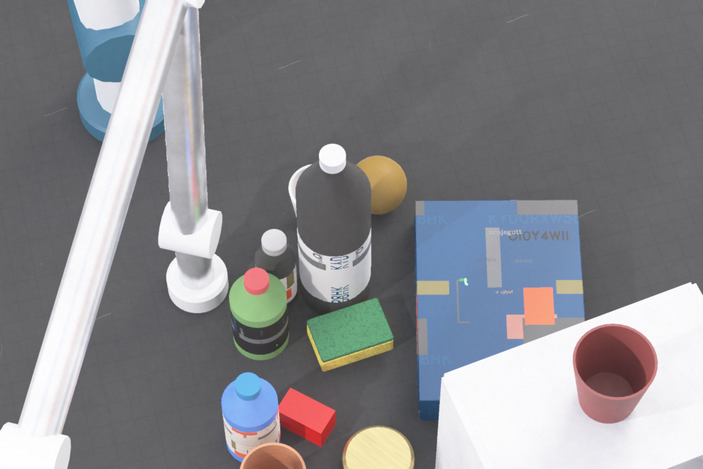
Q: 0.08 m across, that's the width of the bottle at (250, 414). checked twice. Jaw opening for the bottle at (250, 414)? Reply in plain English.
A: 0.08 m wide.
